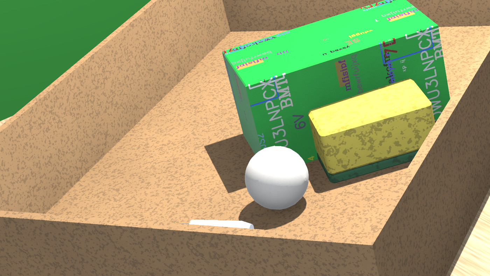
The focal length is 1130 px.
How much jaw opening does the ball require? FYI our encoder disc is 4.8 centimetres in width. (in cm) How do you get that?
Depth ≈ 70.0 cm
Edges: (248, 192), (304, 163)
Span in the image = √((304 − 248)² + (192 − 163)²) = 63 px
Physical span = depth × span in the image ÷ focal length = 70.0 × 63 ÷ 1130 = 3.9 cm
